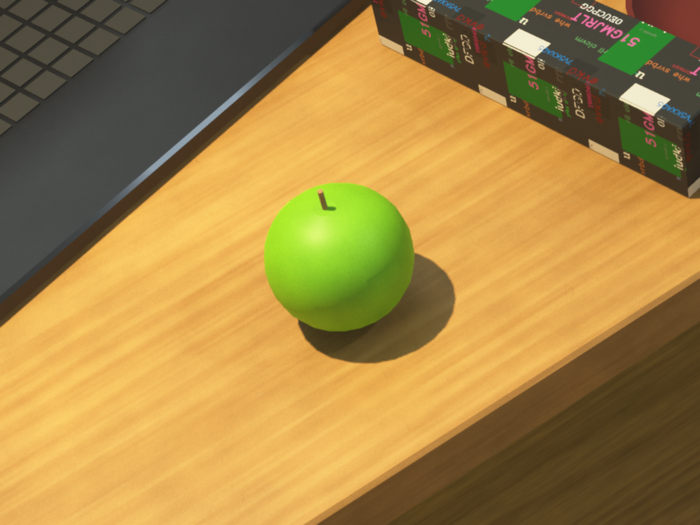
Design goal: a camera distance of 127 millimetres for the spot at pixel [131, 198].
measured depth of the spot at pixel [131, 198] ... 932 millimetres
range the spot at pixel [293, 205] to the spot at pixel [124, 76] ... 191 millimetres
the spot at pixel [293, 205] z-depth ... 833 millimetres
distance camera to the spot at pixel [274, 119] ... 960 millimetres
